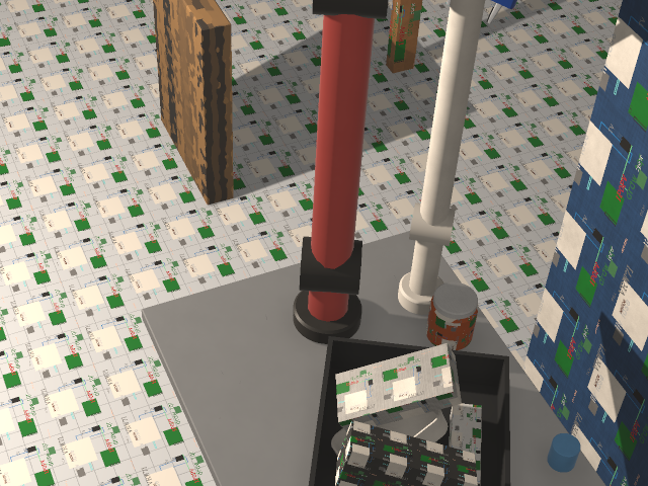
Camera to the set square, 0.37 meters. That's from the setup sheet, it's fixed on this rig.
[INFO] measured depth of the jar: 1.93 meters.
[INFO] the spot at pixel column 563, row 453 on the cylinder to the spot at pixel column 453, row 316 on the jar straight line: 0.29 meters.
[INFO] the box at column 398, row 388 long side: 0.2 meters.
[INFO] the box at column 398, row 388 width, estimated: 0.1 meters.
